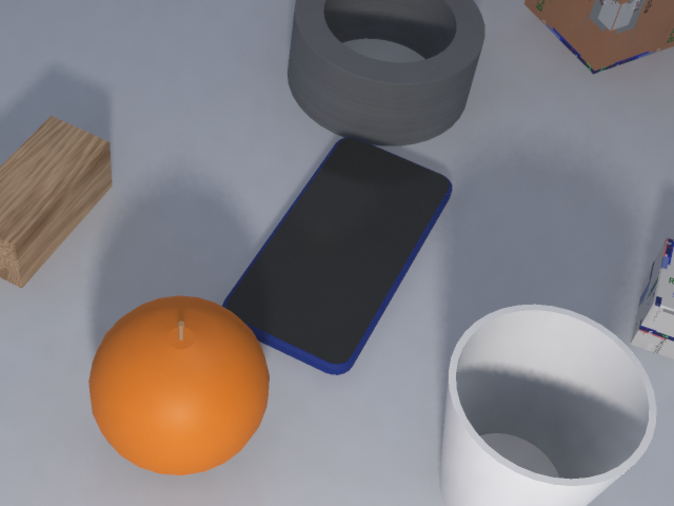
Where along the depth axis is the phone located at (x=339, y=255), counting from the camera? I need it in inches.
Estimated at 22 inches.
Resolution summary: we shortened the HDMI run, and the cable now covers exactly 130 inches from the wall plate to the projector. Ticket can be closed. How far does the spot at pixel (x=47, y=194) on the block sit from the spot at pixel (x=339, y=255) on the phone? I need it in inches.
About 6 inches apart.
